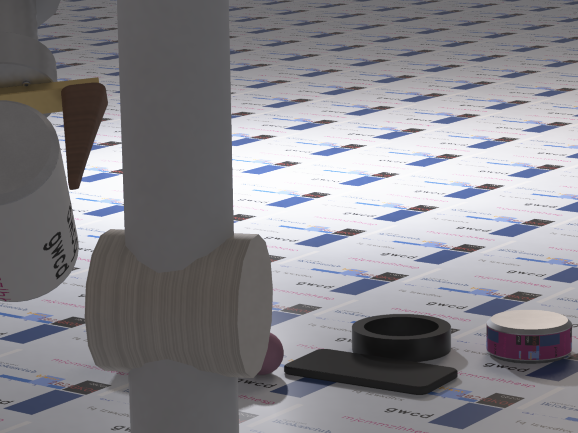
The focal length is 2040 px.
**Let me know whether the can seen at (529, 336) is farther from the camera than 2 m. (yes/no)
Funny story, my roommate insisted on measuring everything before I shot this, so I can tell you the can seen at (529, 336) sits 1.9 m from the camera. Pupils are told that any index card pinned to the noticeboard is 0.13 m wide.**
no

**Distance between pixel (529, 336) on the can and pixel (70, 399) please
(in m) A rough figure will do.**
0.4 m

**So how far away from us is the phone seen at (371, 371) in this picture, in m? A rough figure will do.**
1.9 m

